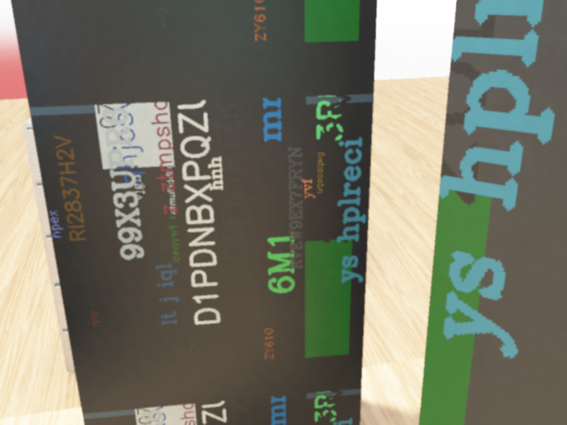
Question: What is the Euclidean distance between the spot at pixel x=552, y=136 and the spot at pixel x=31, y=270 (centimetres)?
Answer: About 197 cm

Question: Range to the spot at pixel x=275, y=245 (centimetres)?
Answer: About 19.2 cm

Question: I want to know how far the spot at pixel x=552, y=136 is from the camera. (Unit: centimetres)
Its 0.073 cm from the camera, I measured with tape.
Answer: It looks closer to 9.5 cm, so I'd double-check that 0.073 cm.

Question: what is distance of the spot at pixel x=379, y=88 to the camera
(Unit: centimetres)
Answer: About 438.4 cm

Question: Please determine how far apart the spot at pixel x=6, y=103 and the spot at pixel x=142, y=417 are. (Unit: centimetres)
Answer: About 438.1 cm

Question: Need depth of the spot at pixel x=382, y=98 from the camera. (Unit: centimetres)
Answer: About 408.2 cm

